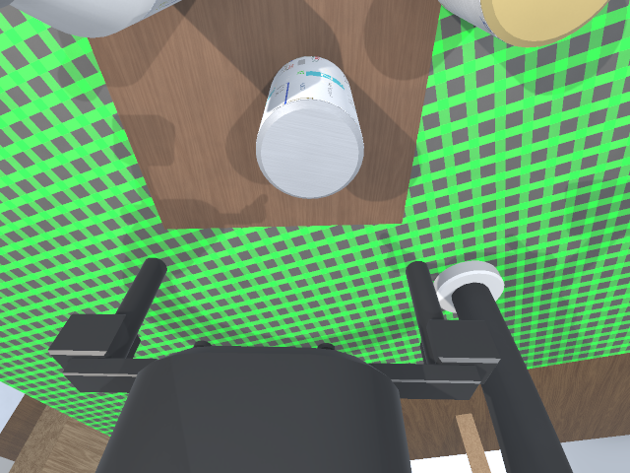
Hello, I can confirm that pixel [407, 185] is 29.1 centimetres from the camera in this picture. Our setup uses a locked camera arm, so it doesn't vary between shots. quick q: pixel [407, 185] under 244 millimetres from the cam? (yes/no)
no
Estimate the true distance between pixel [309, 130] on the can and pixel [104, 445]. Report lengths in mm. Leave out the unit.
1745
